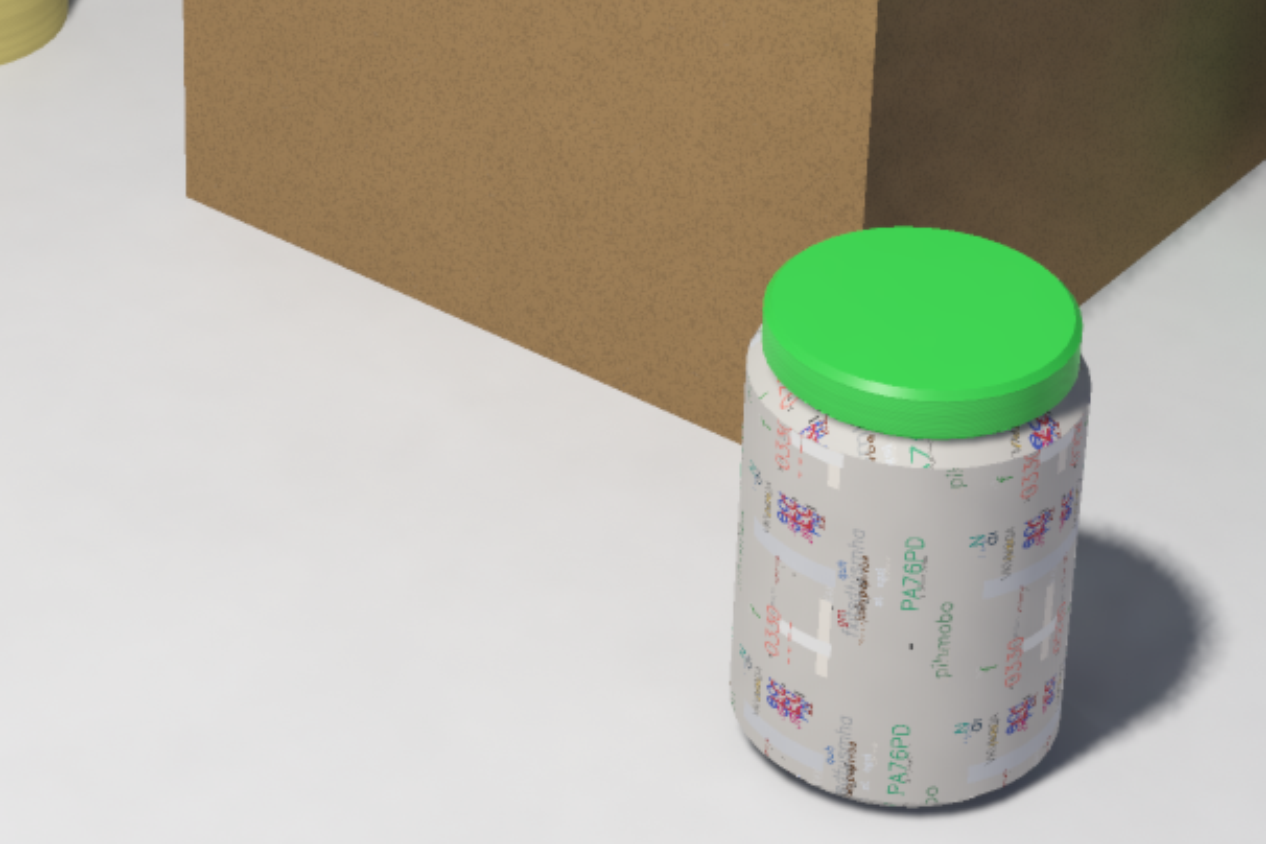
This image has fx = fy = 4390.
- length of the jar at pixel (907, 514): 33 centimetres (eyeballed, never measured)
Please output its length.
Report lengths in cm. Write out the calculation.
Distance from the camera: about 116.5 cm
Endpoints: (895, 805), (927, 228)
Size in pixels = sqrt((927 - 895)^2 + (805 - 228)^2) = 578 px
Real size = distance from the camera * size in pixels / focal length = 116.5 * 578 / 4390 = 15.3 cm
